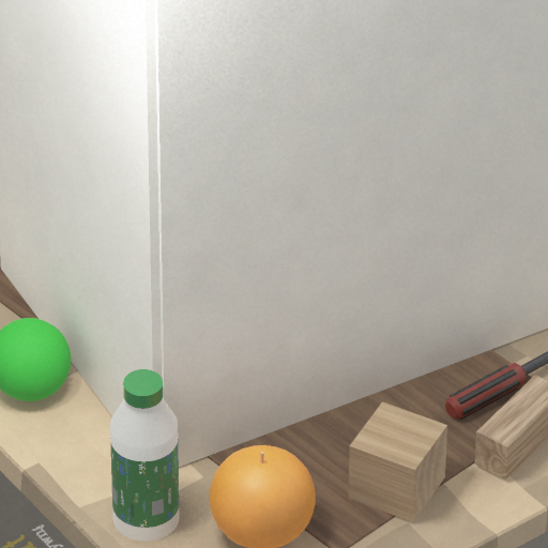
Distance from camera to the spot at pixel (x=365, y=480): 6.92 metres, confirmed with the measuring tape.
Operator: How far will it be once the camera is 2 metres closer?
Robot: It works out to 4.92 metres.
